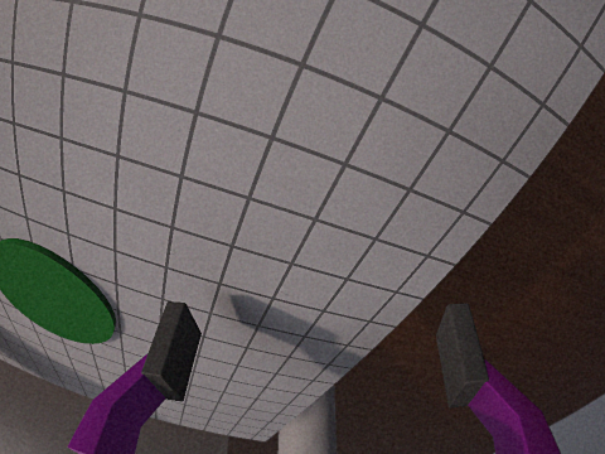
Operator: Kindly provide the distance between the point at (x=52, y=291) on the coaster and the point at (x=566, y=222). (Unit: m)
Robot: 1.493
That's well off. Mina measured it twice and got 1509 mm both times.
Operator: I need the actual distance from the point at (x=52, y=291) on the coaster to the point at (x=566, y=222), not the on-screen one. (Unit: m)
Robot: 1.509
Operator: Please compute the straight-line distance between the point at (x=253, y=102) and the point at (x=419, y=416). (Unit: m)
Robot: 2.95
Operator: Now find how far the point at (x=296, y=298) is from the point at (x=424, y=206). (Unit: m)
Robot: 0.071
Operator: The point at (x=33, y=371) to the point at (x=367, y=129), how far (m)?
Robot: 0.372
